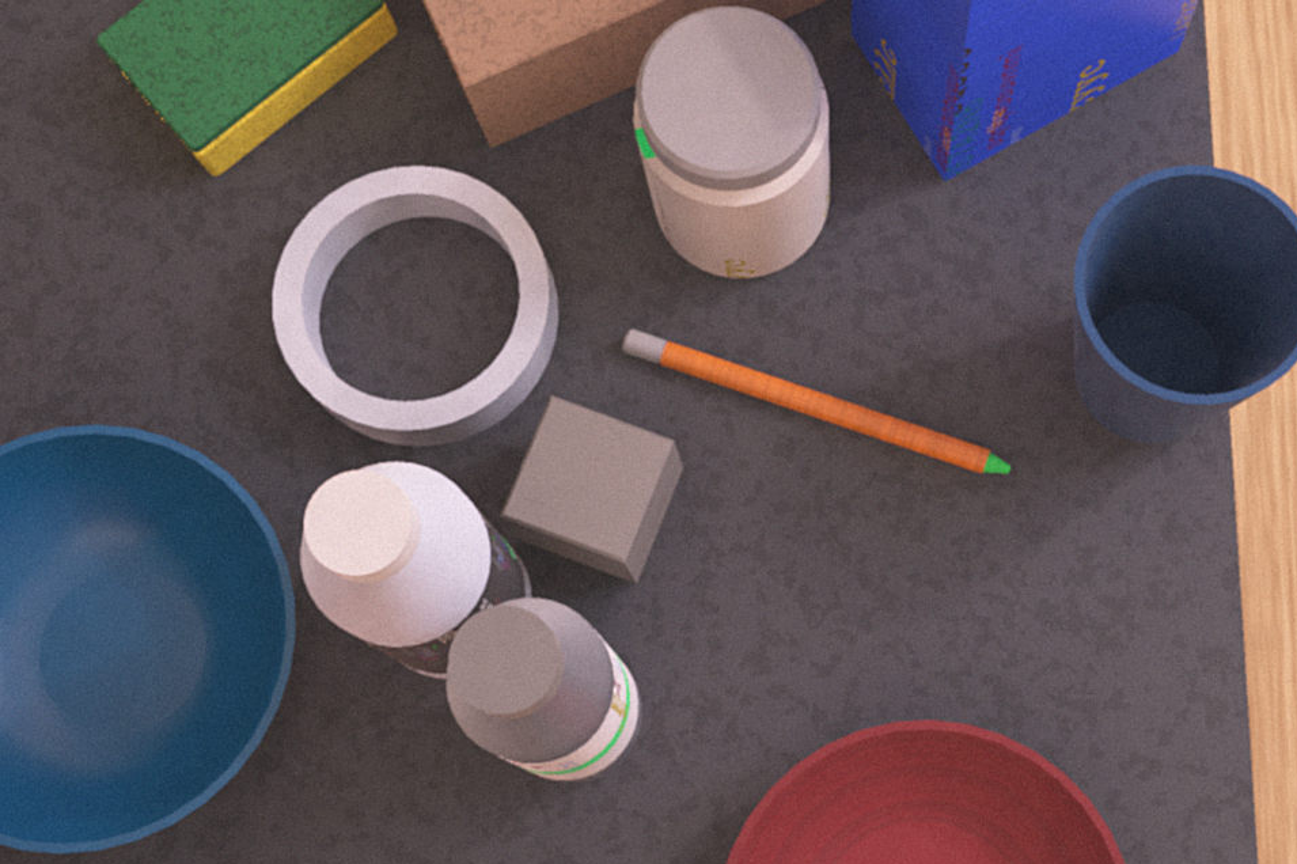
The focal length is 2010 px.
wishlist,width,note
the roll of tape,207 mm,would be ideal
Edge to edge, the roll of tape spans 100 mm.
